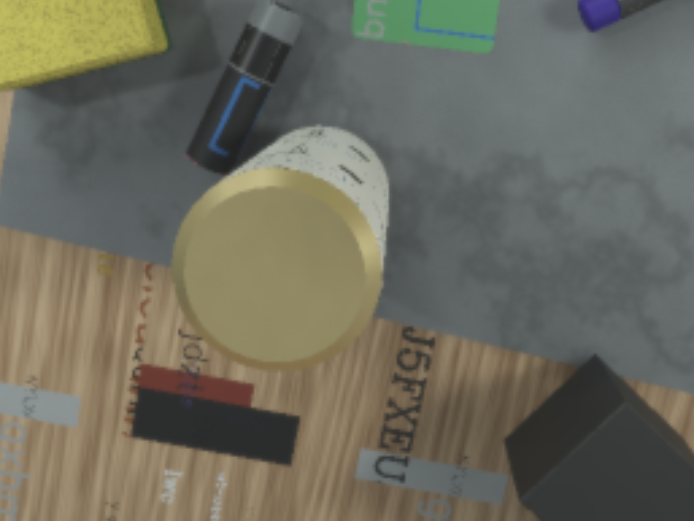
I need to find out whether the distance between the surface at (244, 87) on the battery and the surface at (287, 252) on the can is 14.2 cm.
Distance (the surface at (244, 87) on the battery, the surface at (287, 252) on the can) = 12.5 cm.
